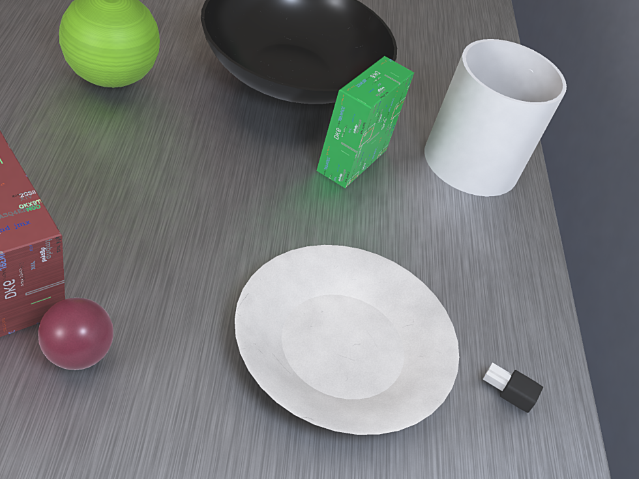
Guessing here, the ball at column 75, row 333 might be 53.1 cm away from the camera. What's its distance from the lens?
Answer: Its depth is about 43.5 cm.
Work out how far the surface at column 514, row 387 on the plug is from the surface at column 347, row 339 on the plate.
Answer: Estimated: 11.4 cm.
